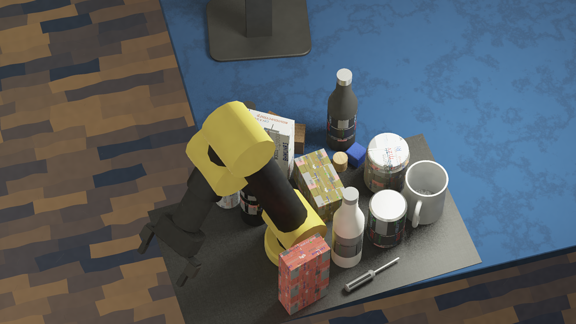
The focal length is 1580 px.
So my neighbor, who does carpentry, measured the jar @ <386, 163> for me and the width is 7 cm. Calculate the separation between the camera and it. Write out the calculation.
Physical size = 7.0 cm (from the question)
Edges: (365, 161), (408, 165)
Size in the image = √((408 - 365)² + (165 - 161)²) = 43 px
Depth = focal length · physical size / size in the image = 1580 · 7.0 / 43 = 257.2 cm
